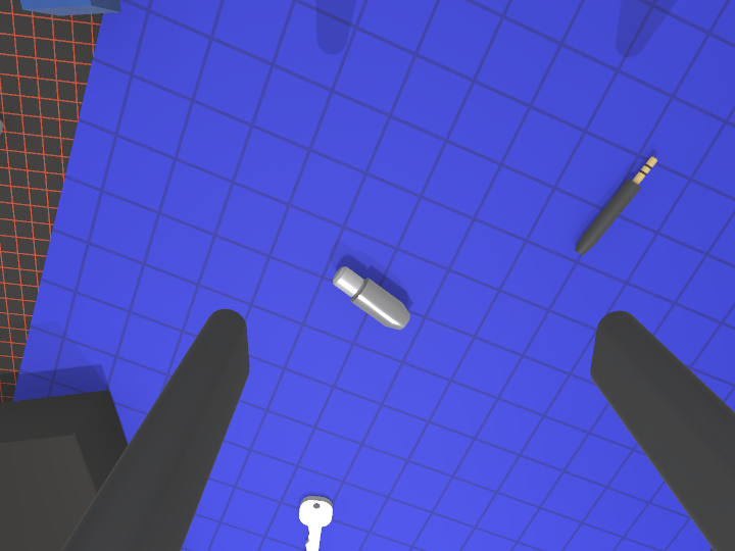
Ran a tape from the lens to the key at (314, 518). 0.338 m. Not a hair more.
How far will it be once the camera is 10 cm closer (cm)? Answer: 23.8 cm
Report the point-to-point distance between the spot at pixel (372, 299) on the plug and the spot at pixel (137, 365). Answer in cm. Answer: about 13.6 cm
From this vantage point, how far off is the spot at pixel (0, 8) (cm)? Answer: about 24.9 cm
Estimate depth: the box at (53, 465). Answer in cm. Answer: about 28.1 cm
